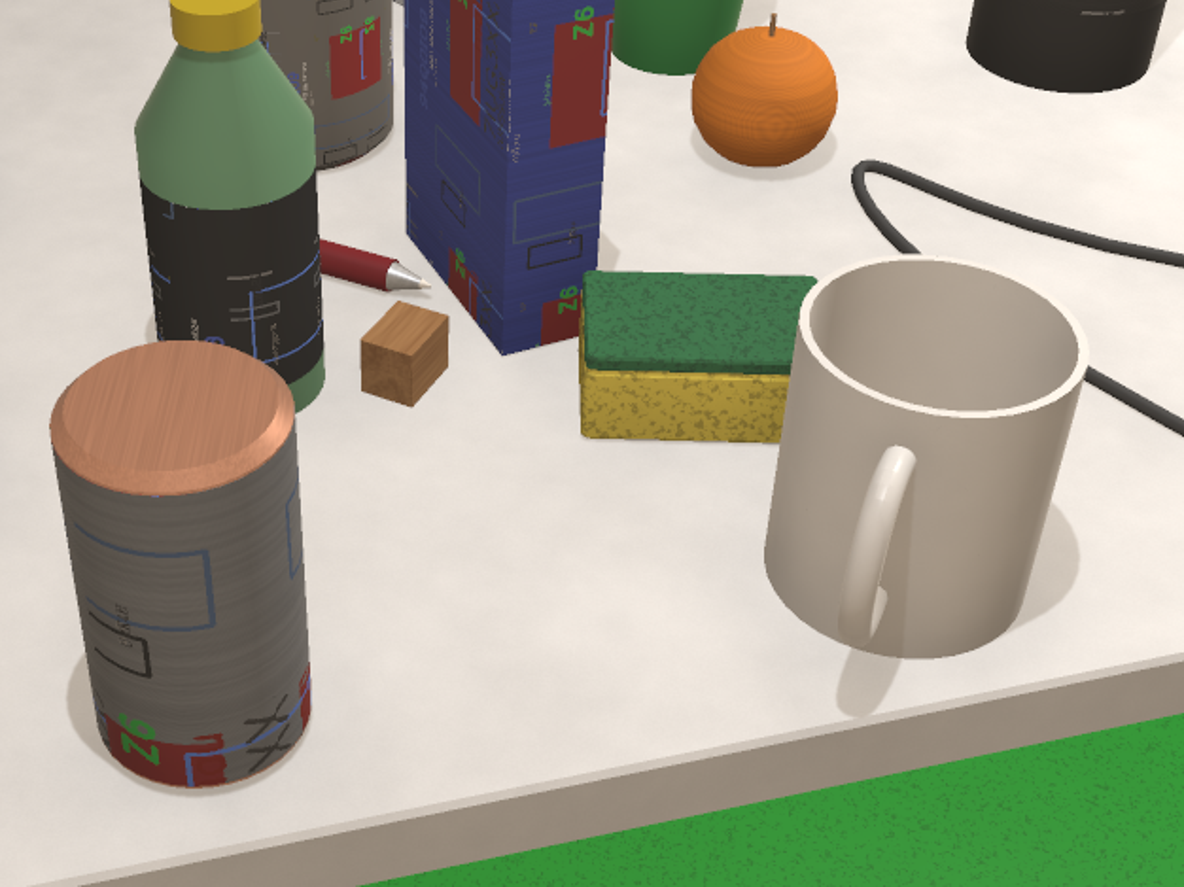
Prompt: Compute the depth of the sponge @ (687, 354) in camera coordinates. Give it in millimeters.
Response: 656

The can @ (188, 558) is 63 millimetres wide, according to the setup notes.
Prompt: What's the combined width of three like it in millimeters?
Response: 189

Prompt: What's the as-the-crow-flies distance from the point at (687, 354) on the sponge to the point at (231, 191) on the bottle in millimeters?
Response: 171

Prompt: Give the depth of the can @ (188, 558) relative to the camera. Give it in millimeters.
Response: 490

